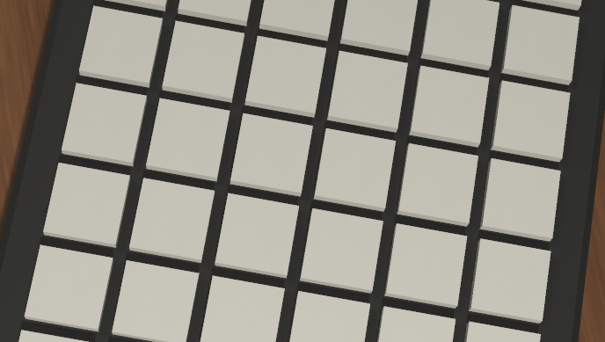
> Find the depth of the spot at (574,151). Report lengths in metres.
0.354 metres
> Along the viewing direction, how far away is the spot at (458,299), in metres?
0.343 metres
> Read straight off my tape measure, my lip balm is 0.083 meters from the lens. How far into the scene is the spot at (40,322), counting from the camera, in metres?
0.334 metres
